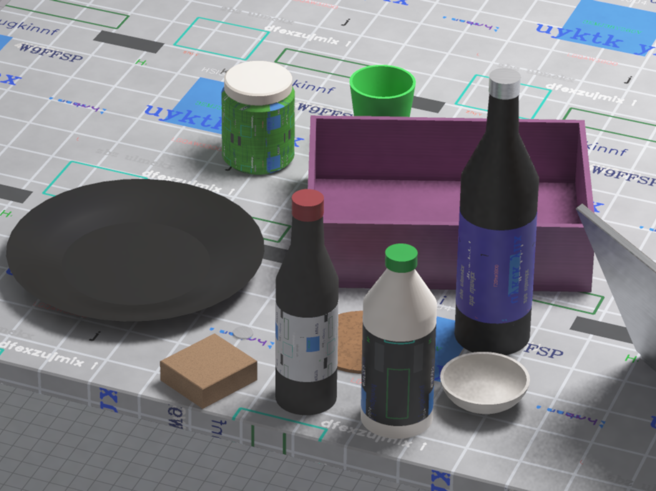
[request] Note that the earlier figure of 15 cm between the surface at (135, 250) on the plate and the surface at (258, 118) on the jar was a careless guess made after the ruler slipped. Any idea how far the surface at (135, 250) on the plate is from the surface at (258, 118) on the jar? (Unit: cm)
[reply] 21
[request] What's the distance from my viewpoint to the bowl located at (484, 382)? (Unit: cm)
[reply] 305
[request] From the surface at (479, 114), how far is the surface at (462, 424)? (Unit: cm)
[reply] 58
